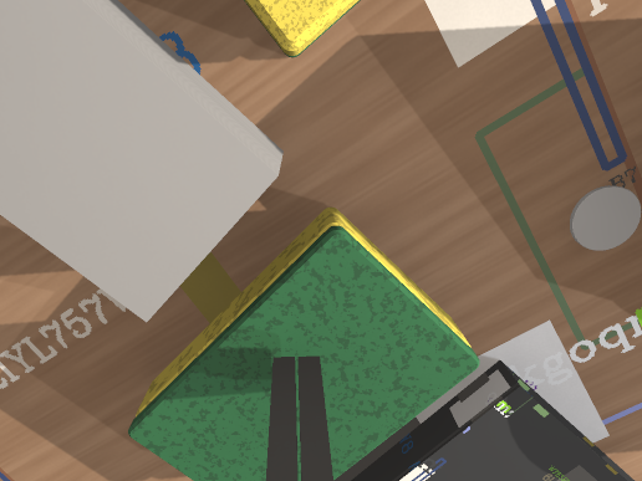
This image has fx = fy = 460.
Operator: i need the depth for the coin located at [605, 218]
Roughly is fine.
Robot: 6 inches.
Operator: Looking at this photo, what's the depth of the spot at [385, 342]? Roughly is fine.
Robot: 5 inches.
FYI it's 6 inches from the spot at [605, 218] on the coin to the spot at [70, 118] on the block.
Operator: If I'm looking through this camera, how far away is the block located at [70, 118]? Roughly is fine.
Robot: 4 inches.
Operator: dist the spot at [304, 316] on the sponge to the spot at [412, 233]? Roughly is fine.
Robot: 2 inches.
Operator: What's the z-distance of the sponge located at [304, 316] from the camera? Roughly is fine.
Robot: 5 inches.
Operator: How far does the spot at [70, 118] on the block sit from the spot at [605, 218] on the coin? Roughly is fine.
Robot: 6 inches.
